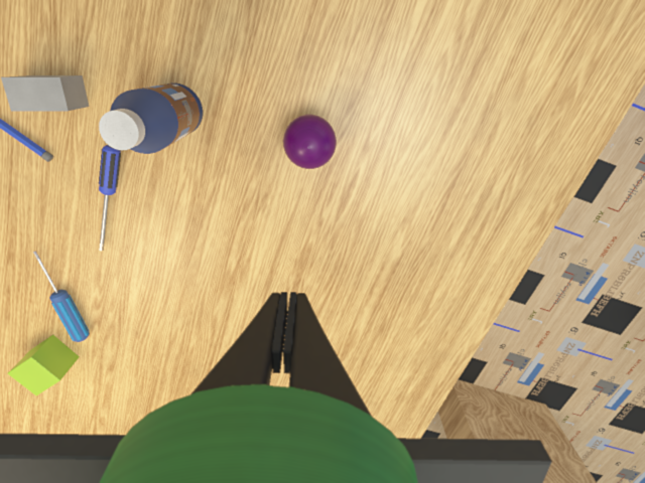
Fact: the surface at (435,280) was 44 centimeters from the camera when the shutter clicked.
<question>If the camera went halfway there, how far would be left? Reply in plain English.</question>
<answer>Going by the figure you gave, it's 22 centimeters.</answer>
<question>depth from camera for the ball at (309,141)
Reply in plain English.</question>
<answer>The ball at (309,141) has a depth from the camera of 33 centimeters.</answer>
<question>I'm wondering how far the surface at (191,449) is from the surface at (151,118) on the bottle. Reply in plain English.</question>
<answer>The segment joining the surface at (151,118) on the bottle and the surface at (191,449) has a length of 27 centimeters.</answer>
